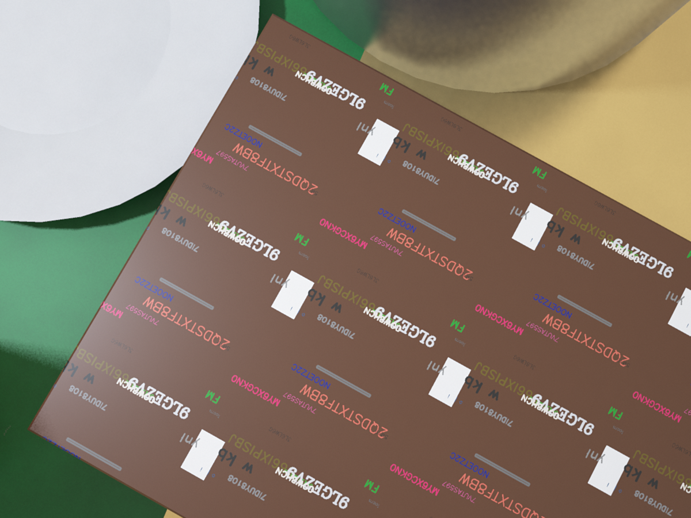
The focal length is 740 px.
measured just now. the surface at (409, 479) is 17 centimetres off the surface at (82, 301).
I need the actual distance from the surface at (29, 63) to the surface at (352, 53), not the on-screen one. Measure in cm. about 15 centimetres
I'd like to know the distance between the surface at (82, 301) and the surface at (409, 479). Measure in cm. 17 centimetres
